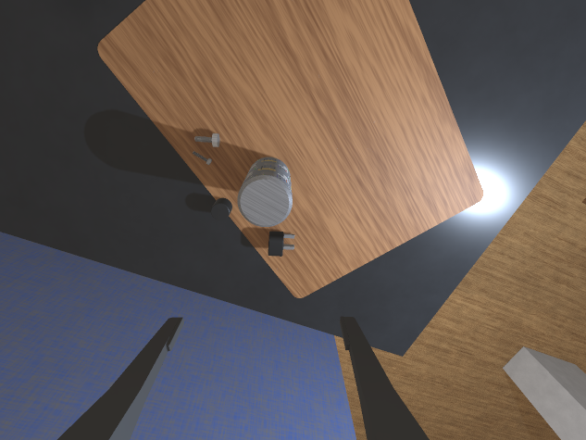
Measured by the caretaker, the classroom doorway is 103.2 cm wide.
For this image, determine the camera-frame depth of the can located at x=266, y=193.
32.8 cm
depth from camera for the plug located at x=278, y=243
45.5 cm
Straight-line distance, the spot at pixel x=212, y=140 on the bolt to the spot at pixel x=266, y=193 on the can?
13.9 cm
